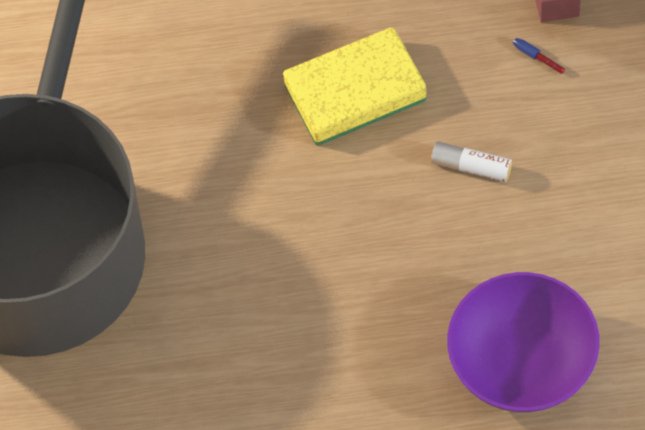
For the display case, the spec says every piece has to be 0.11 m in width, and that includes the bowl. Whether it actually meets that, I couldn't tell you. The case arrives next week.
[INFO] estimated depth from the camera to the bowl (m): 2.29
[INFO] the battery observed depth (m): 2.36
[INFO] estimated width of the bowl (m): 0.13
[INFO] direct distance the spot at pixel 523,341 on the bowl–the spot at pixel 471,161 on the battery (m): 0.18
